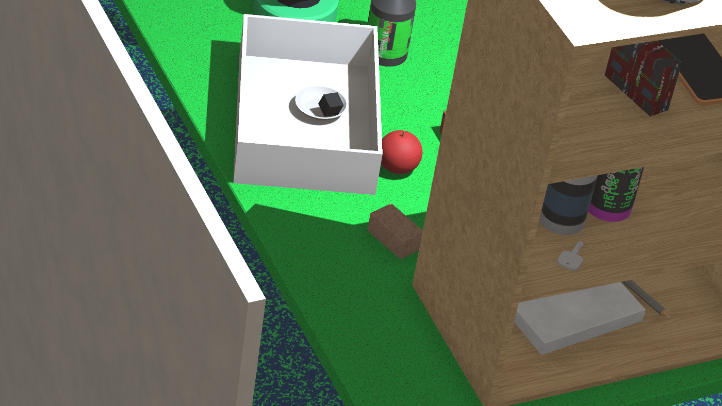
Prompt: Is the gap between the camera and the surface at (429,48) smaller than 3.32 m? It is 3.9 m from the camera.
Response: No

